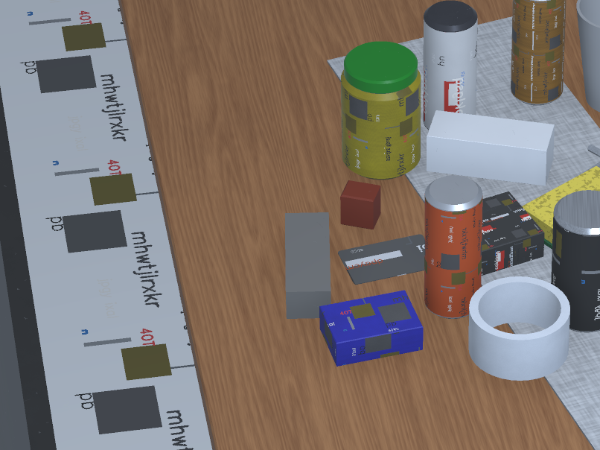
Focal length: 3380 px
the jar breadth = 8cm
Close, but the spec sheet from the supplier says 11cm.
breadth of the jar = 11cm
